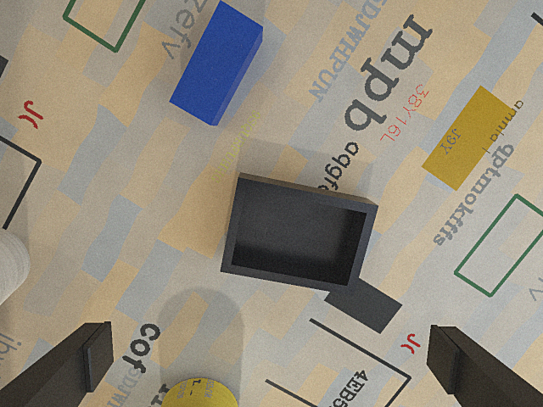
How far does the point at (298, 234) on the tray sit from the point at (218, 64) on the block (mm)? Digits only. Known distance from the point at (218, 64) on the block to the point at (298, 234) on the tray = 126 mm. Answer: 126
